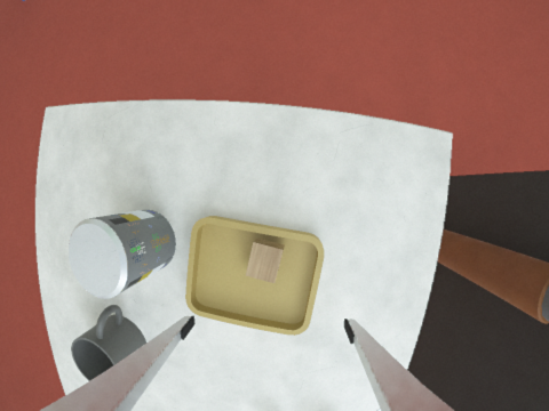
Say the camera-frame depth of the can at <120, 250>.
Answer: 209 mm.
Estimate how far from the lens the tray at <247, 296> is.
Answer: 310 mm.
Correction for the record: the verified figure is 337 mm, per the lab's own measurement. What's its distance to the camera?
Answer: 337 mm.
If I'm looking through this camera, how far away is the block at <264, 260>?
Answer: 305 mm.
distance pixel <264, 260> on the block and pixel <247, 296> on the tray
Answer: 65 mm.
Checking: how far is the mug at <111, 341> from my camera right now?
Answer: 300 mm.
